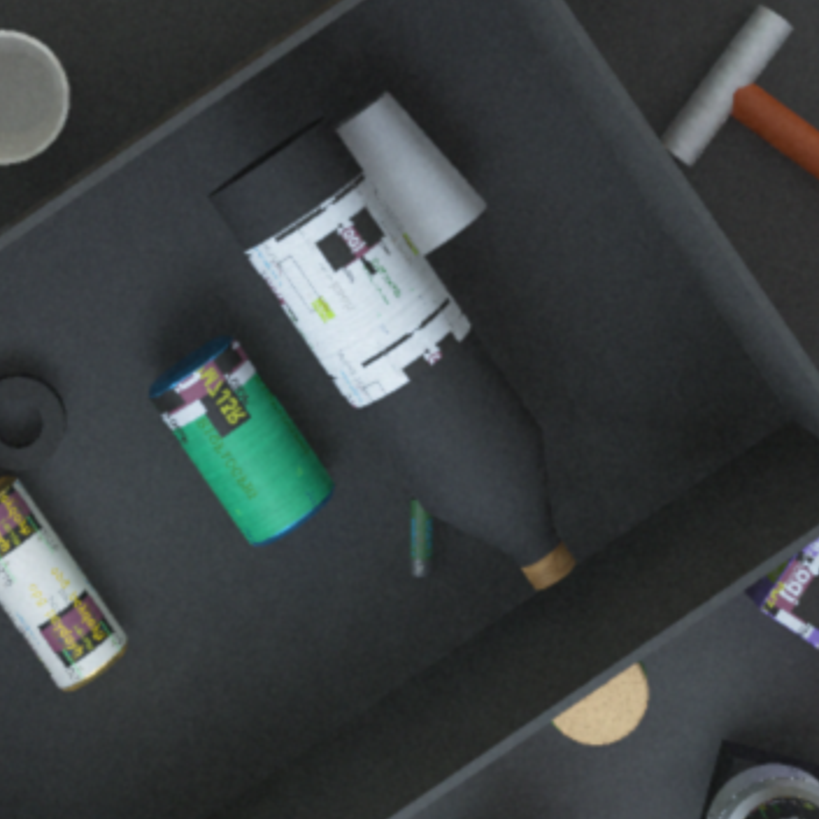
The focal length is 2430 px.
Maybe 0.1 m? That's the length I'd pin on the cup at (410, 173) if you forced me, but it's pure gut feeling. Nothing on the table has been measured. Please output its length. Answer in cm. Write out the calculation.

Depth ≈ 150.8 cm
Opposite edges: (365, 106), (455, 231)
Apparent span = sqrt((455 - 365)^2 + (231 - 106)^2) = 154 px
Physical span = depth * apparent span / focal length = 150.8 * 154 / 2430 = 9.6 cm
